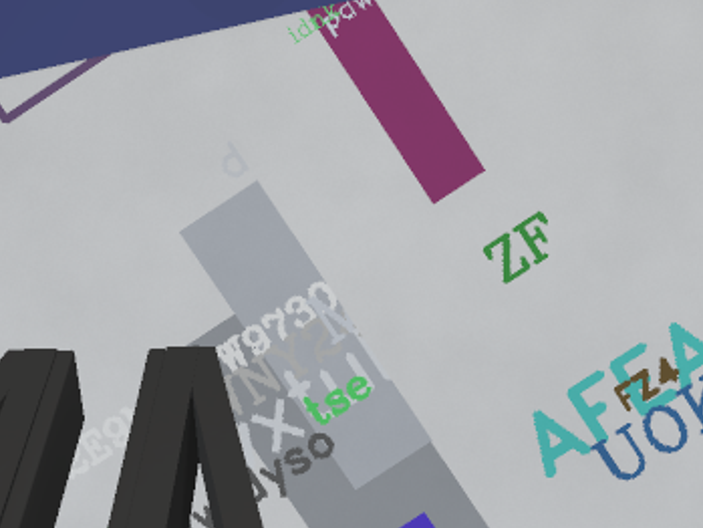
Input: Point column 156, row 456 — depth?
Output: The camera is 10.4 centimeters from point column 156, row 456.
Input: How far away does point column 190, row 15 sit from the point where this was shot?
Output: Depth: 39.5 centimeters.
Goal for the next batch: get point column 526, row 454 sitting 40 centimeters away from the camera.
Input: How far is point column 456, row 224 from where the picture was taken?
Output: 40.4 centimeters.
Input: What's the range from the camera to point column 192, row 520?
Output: Maybe 41.7 centimeters.
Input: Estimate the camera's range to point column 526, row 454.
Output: Its depth is about 41.4 centimeters.
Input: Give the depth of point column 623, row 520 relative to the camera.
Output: Close to 41.7 centimeters.
